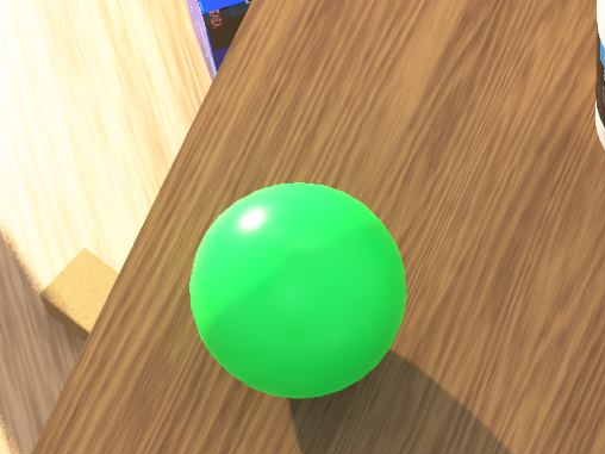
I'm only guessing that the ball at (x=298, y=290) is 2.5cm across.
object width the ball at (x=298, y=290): 6.6cm
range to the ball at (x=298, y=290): 81.2cm
